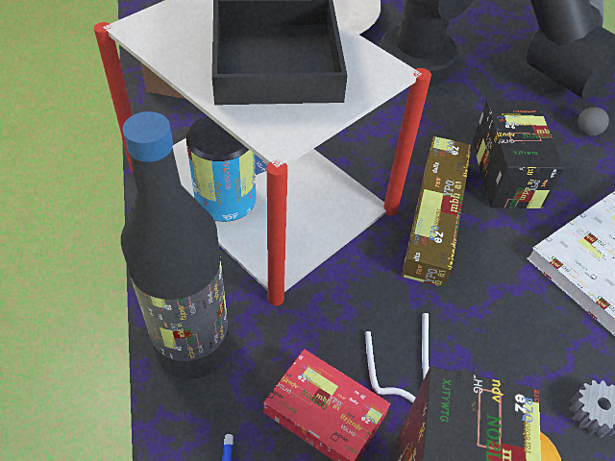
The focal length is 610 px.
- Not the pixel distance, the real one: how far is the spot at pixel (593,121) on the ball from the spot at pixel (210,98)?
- 54.9 centimetres
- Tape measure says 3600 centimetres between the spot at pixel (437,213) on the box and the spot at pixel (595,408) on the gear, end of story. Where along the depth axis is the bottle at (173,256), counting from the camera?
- 46.1 centimetres
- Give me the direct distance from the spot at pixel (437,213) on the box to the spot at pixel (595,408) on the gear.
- 3600 centimetres can't be right. It looks like about 26 centimetres.
